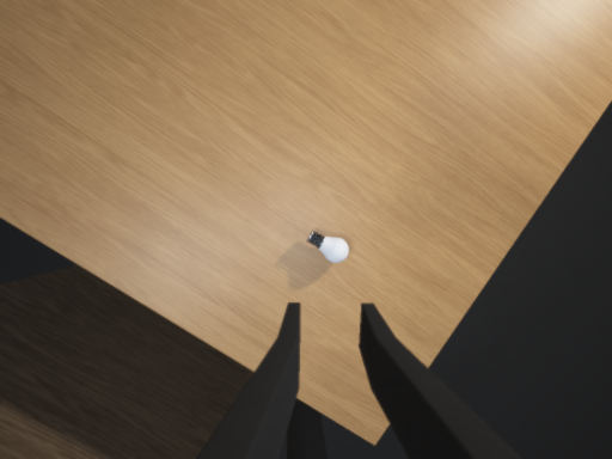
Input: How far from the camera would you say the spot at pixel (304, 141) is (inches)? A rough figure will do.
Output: The depth is 14 inches.
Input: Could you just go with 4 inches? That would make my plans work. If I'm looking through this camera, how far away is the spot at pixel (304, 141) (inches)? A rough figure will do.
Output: Close to 14 inches.
